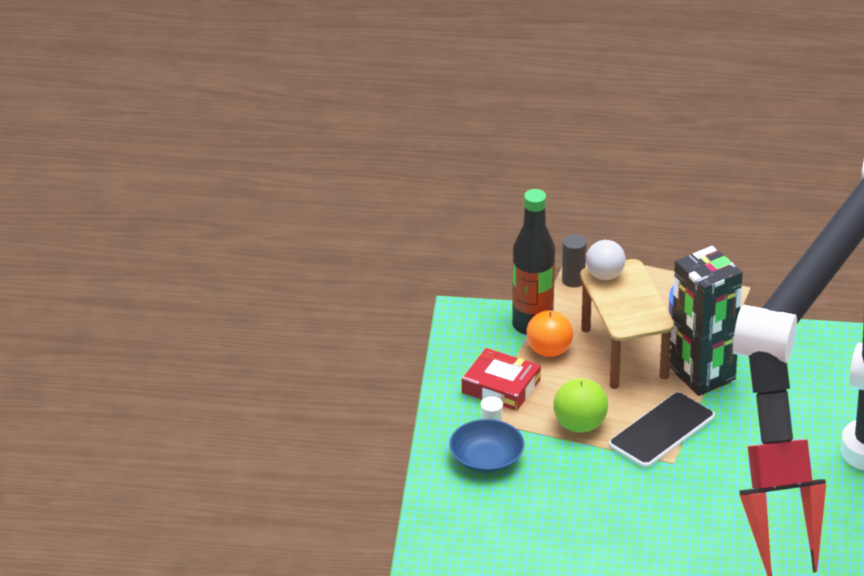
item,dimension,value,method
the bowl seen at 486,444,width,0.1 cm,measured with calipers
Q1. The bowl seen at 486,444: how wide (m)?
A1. About 0.1 m, going by the photo. Is 0.1 cm a typo?

